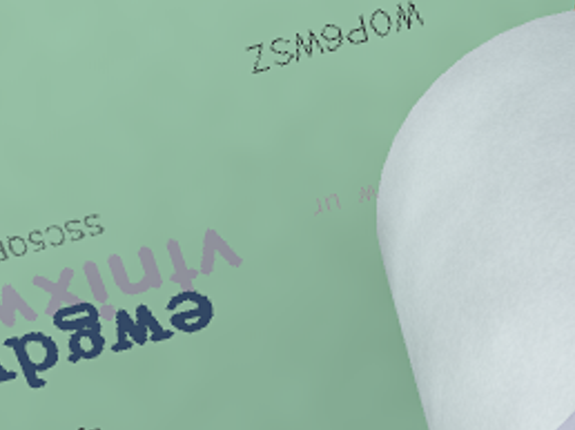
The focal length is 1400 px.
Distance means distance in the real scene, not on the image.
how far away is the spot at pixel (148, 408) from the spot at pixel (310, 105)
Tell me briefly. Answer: Just about 7.9 cm.
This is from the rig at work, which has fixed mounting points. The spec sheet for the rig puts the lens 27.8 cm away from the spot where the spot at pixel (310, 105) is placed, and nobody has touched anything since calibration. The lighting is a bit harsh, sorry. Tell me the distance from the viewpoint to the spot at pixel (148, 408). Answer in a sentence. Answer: The camera is 30.7 cm from the spot at pixel (148, 408).
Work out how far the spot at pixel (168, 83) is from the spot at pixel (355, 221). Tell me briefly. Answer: Straight line: 4.9 cm.
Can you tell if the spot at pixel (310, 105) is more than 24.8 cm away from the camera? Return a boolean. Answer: true
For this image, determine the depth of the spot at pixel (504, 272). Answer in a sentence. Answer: The depth is 21.2 cm.
